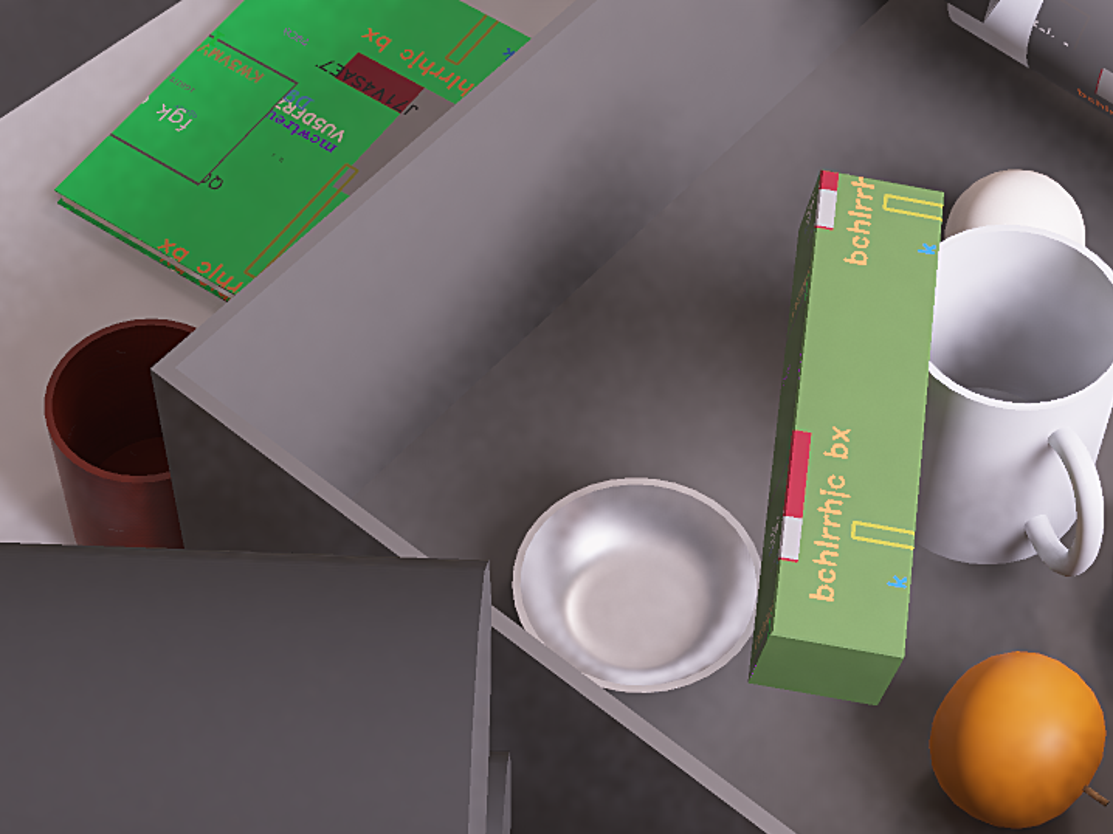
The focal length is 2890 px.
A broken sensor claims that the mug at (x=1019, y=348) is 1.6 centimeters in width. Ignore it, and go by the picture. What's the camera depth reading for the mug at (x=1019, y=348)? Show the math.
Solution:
Physical size: about 6.8 cm
Opposite edges: (928, 390), (1110, 406)
Size in the image = sqrt((1110 - 928)^2 + (406 - 390)^2) = 183 px
Distance = focal length * physical size / size in the image = 2890 * 6.8 / 183 = 107.4 cm
